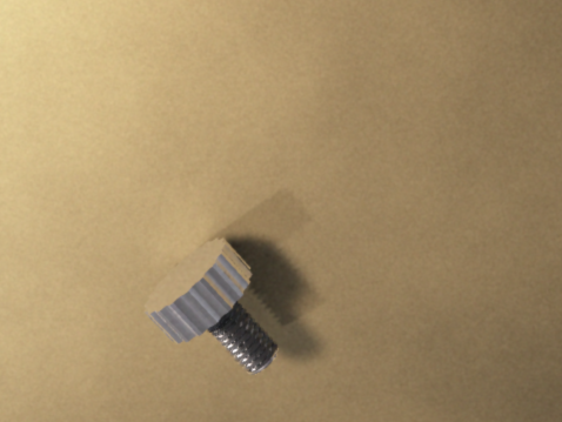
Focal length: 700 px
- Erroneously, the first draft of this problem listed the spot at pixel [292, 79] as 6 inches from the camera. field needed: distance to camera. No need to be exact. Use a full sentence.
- The spot at pixel [292, 79] is at a depth of 10 inches.
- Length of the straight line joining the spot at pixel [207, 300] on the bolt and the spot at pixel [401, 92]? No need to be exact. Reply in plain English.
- Straight-line distance, the spot at pixel [207, 300] on the bolt to the spot at pixel [401, 92]: 4 inches.
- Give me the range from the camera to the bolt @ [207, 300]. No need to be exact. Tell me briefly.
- The camera is separated from the bolt @ [207, 300] by 9 inches.
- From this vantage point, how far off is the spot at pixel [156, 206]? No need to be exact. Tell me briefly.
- The depth of the spot at pixel [156, 206] is 10 inches.
